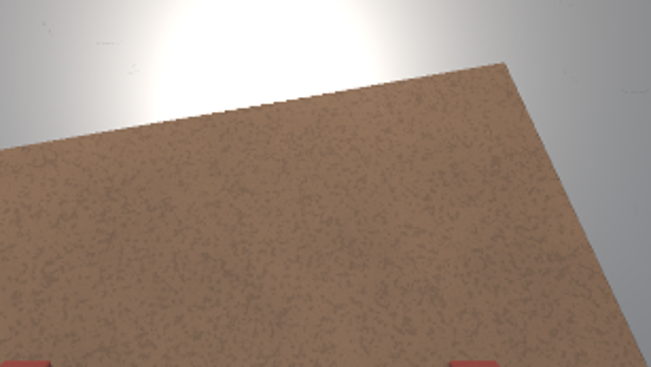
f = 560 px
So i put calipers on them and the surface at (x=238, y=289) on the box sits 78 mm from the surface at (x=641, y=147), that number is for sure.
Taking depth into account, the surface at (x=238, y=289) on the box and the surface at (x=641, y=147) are 78 mm apart.
